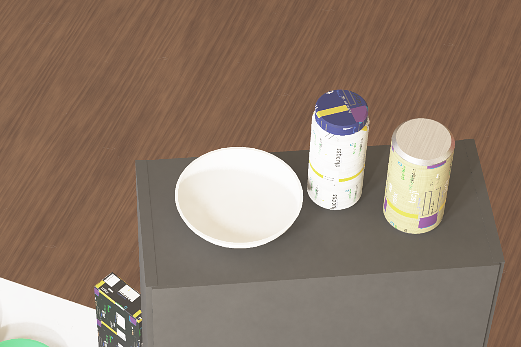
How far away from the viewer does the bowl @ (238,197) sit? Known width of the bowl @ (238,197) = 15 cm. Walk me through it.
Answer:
Physical span = 15.0 cm (as stated)
Edge pixels: (175, 197), (303, 197)
Apparent span = 303 - 175 = 128 px
Focal length ≈ 1780 px
Depth = focal length × physical span / apparent span = 1780 × 15.0 / 128 = 208.6 cm
